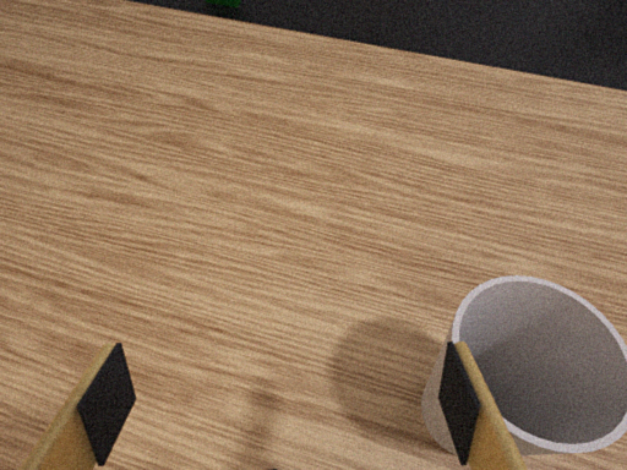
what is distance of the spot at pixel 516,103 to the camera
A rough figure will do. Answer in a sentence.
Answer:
The z-distance from the camera to the spot at pixel 516,103 is 46 cm.
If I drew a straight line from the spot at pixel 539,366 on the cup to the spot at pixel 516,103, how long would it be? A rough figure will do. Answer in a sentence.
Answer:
Measured point to point, the spot at pixel 539,366 on the cup and the spot at pixel 516,103 are 33 cm apart.
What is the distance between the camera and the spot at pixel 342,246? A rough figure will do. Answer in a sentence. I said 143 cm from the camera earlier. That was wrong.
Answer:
In camera coordinates, the spot at pixel 342,246 has a depth of 34 cm.
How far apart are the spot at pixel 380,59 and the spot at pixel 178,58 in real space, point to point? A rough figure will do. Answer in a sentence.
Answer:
The distance from the spot at pixel 380,59 to the spot at pixel 178,58 is 24 cm.
